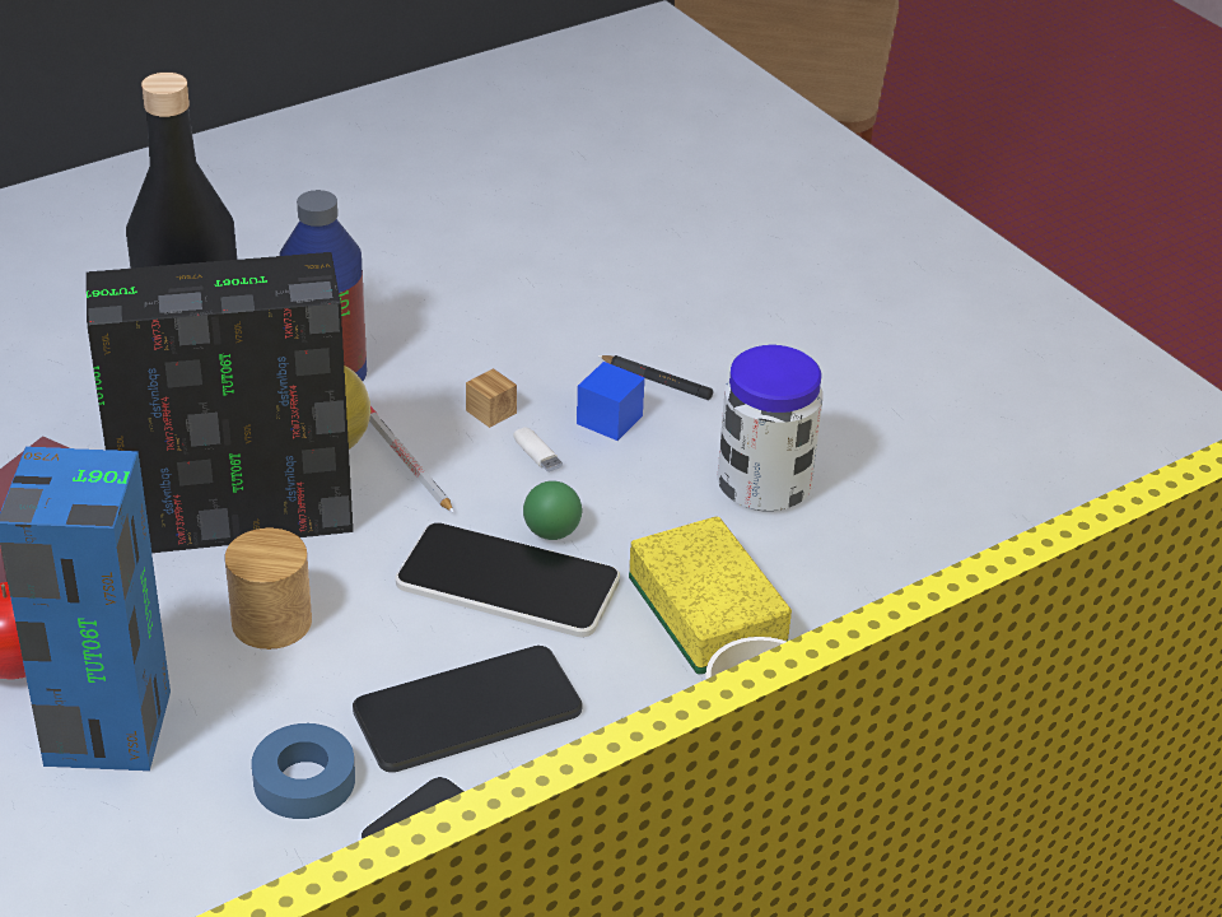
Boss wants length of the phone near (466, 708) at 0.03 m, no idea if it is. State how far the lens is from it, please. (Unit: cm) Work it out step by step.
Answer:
True size ≈ 14.1 cm
Edges: (366, 737), (567, 677)
Apparent size = √((567 - 366)² + (737 - 677)²) = 210 px
Focal length ≈ 2120 px
Depth = focal length × true size / apparent size = 2120 × 14.1 / 210 = 142.3 cm
